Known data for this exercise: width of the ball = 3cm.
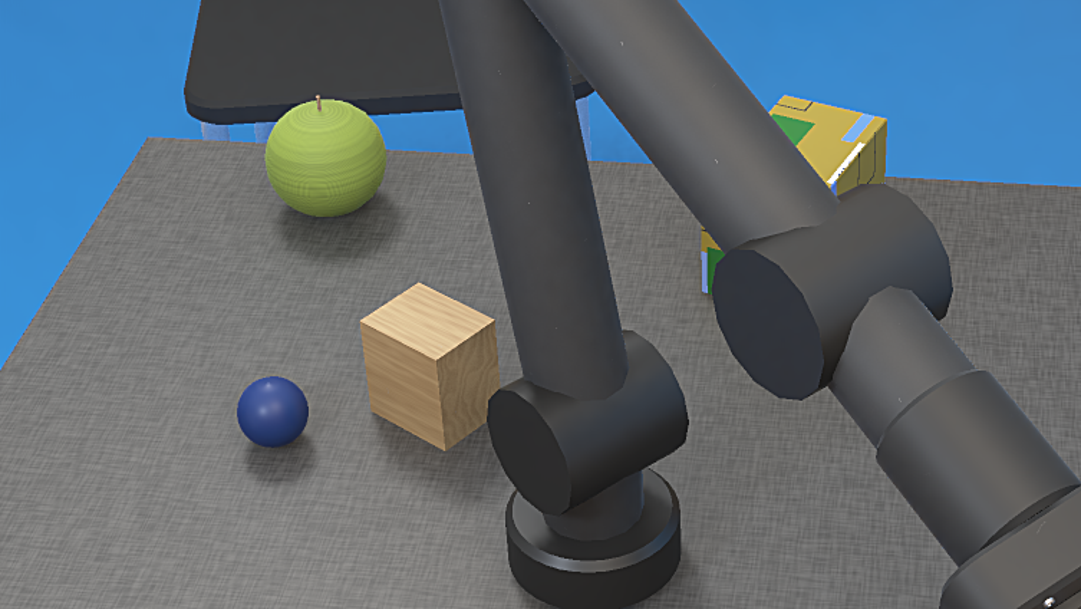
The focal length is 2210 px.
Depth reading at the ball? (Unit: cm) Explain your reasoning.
True span ≈ 3.0 cm (given)
Edges: (237, 412), (307, 412)
Span in pixels = 307 − 237 = 70 px
Depth = focal length × true span ÷ span in pixels = 2210 × 3.0 ÷ 70 = 94.7 cm
